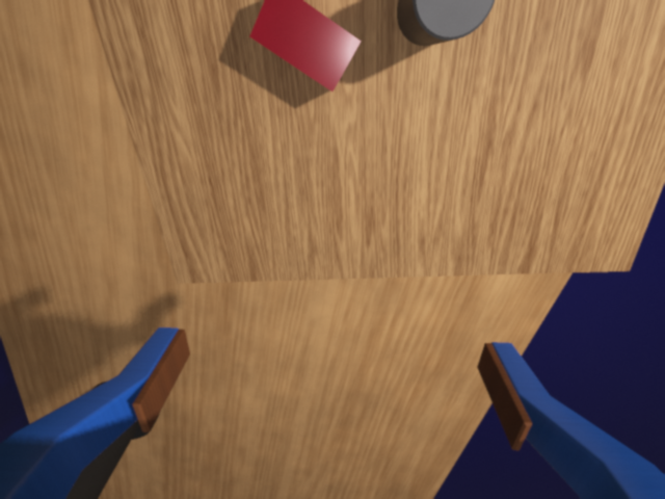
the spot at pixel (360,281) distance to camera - 35.4cm
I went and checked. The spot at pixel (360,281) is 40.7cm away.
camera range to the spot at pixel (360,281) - 40.7cm
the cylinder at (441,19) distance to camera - 21.6cm
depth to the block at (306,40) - 25.7cm
